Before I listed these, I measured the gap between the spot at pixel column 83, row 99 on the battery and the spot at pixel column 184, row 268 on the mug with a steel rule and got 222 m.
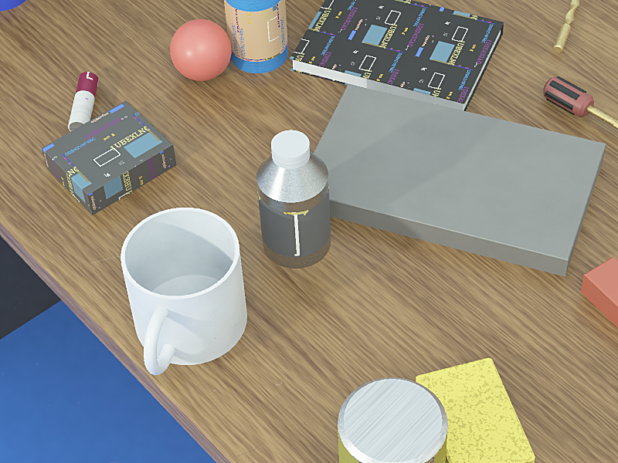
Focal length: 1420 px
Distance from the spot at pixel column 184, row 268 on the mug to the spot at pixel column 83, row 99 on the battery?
About 222mm, going by the photo. Is 222 m a typo?
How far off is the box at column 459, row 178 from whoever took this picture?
Roughly 1205mm.
